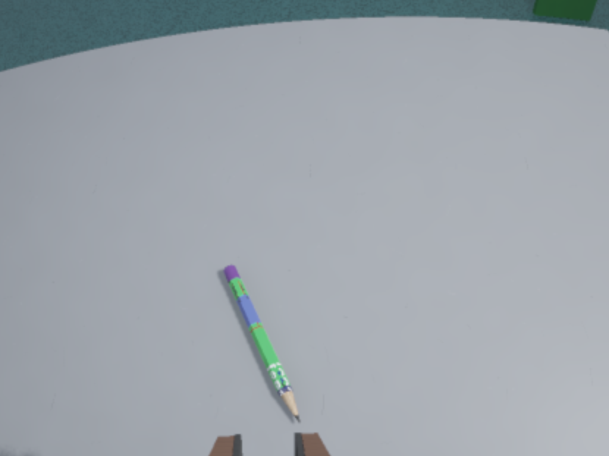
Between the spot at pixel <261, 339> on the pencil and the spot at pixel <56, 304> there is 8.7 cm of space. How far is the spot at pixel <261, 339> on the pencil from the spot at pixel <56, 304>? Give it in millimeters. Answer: 87mm
